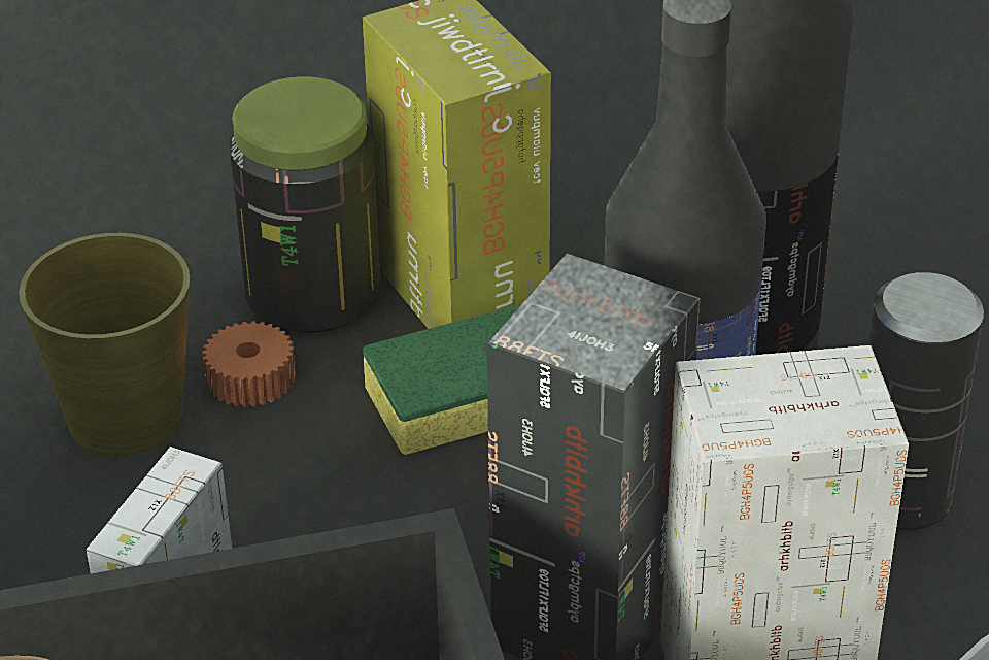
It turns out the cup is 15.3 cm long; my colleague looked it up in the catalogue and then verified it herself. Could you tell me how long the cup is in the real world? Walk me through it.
Actual size: about 15.3 cm (from the question)
So the length is 15.3 cm.
